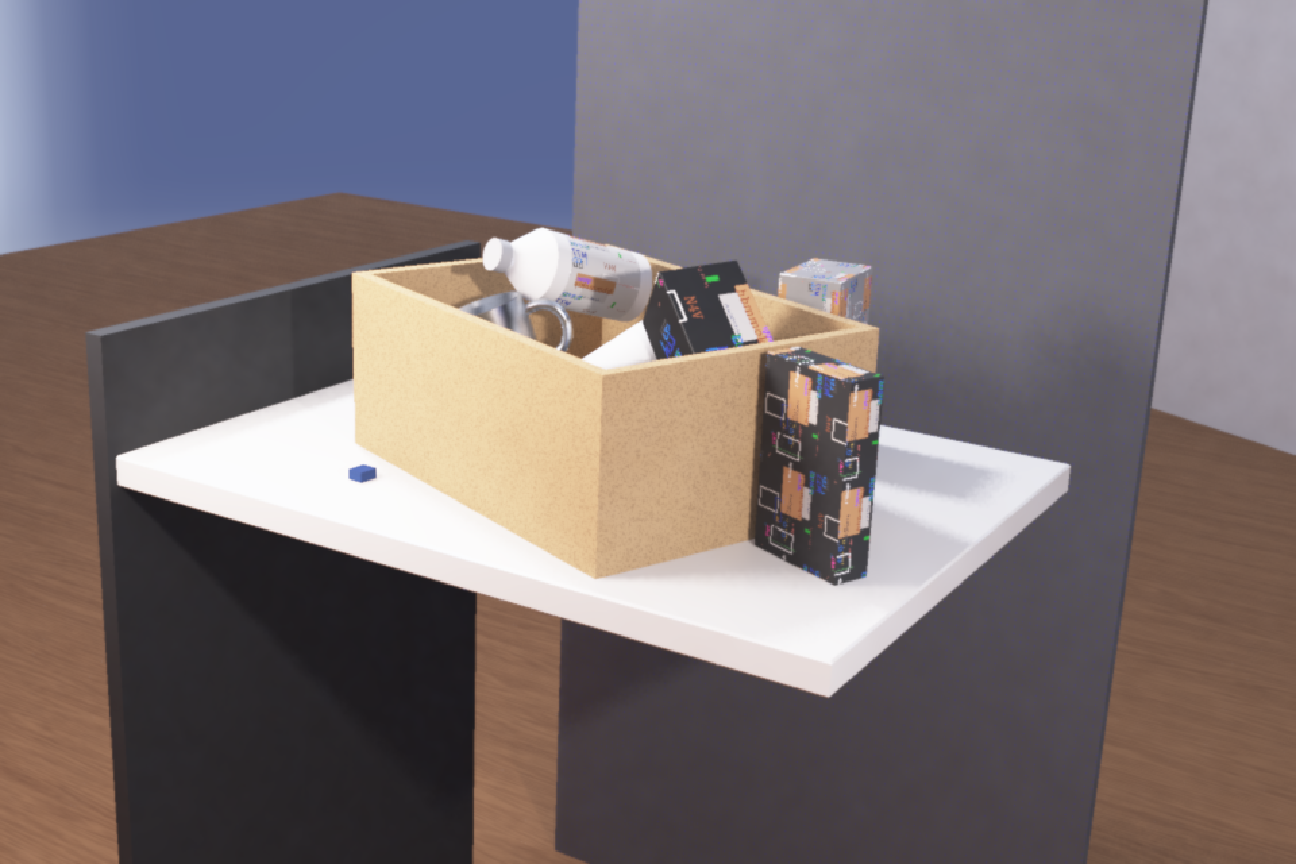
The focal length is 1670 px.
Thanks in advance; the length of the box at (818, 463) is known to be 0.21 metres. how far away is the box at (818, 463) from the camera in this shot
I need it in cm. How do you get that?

Actual span ≈ 21.0 cm (from the question)
Endpoints: (807, 572), (826, 356)
Apparent span = sqrt((826 - 807)^2 + (572 - 356)^2) = 217 px
Depth = focal length * actual span / apparent span = 1670 * 21.0 / 217 = 161.6 cm
